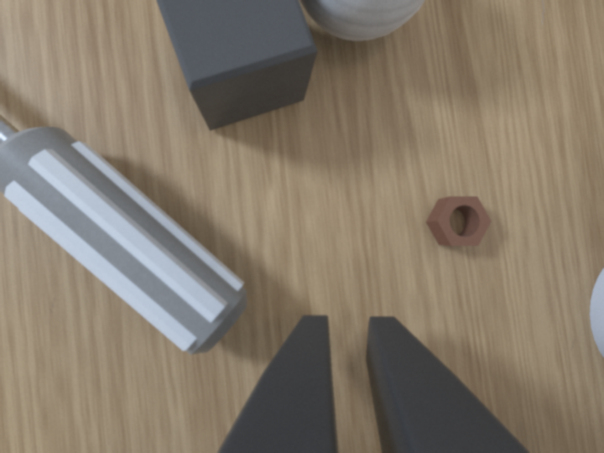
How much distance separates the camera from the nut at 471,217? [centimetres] The camera is 11.6 cm from the nut at 471,217.
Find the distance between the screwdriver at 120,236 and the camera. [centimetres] That's 8.5 cm.
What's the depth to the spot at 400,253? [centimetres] Depth: 11.7 cm.
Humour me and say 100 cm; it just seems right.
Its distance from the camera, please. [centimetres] Roughly 11.7 cm.
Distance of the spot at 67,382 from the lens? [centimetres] The camera is 10.5 cm from the spot at 67,382.
